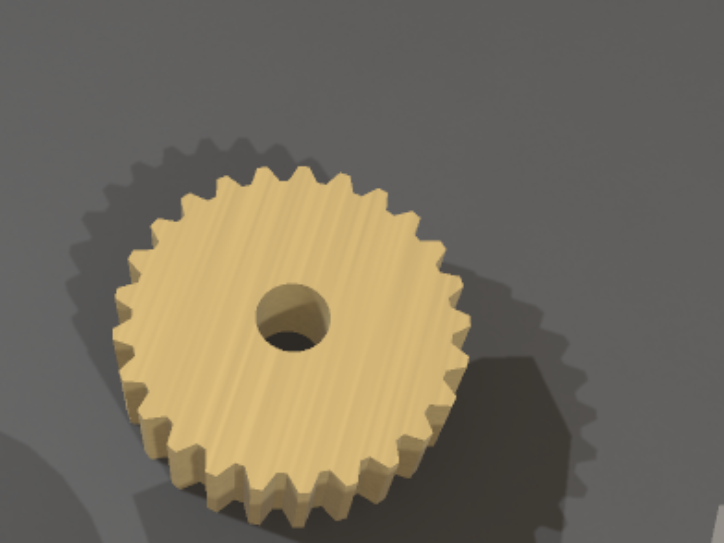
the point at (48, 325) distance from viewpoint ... 14 centimetres
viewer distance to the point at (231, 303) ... 13 centimetres
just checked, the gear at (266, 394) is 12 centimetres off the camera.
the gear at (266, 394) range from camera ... 12 centimetres
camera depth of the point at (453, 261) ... 14.3 centimetres
